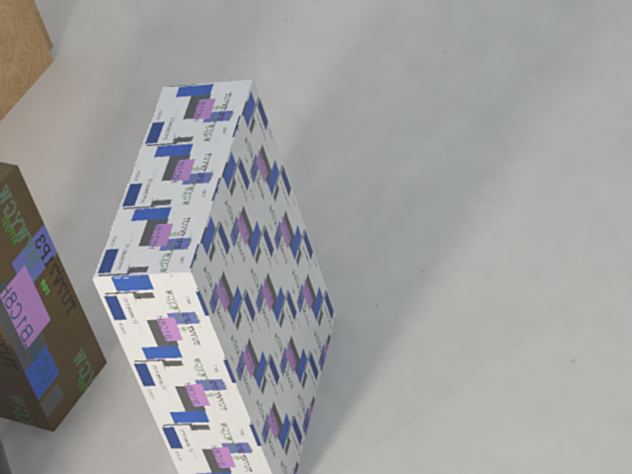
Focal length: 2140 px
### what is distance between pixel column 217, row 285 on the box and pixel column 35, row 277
Roughly 0.7 ft.

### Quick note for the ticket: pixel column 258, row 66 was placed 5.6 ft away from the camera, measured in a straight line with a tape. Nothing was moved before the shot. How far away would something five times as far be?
28 ft.

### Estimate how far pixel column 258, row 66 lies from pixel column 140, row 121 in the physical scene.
Roughly 0.3 ft.

